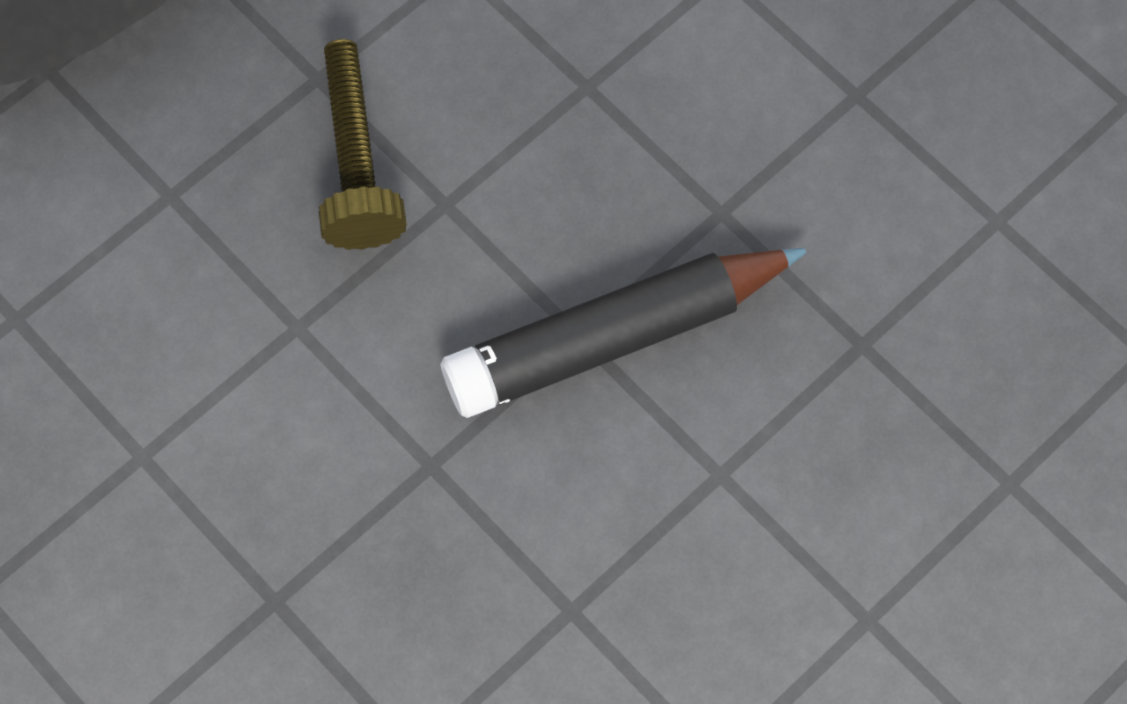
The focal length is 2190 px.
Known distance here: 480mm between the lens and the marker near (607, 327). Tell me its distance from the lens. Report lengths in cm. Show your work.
Depth = 48.0 cm (from the question)
There's nothing to calculate: the depth is 48.0 cm.
